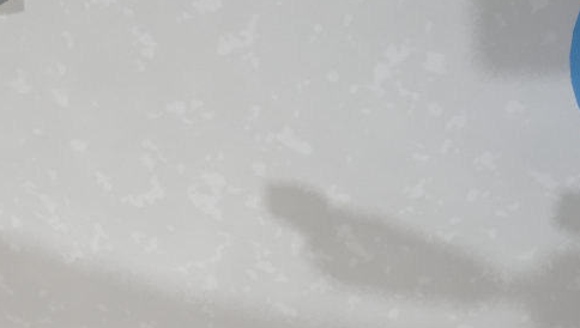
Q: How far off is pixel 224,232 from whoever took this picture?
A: 23.1 cm.
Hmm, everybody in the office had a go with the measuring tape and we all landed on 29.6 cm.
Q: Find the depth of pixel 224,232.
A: 29.6 cm.
